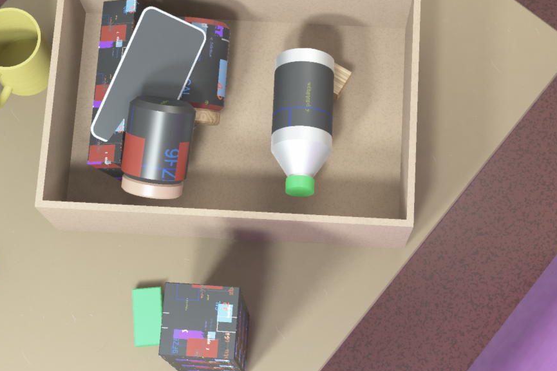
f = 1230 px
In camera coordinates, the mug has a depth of 1.4 metres.
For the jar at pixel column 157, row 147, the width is 0.07 metres.
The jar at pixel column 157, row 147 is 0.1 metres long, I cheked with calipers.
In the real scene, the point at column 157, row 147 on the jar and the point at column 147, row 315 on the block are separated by 0.2 metres, point to point.
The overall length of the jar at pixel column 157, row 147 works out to 0.1 metres.
